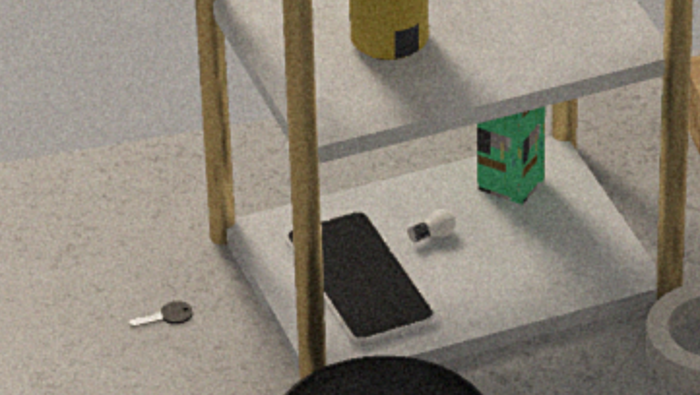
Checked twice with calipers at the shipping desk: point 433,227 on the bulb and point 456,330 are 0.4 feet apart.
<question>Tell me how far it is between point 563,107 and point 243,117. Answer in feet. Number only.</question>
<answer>4.9</answer>
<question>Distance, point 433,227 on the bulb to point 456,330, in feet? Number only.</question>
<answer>0.4</answer>
